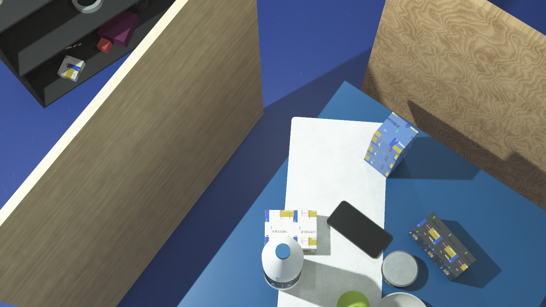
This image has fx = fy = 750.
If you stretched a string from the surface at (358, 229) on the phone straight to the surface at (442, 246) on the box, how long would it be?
roughly 20 cm

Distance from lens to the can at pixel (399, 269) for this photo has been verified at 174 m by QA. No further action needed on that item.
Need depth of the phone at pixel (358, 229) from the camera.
roughly 180 cm

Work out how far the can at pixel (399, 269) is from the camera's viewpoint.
174 m can't be right. It looks like about 174 cm.

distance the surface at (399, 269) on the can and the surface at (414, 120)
roughly 69 cm

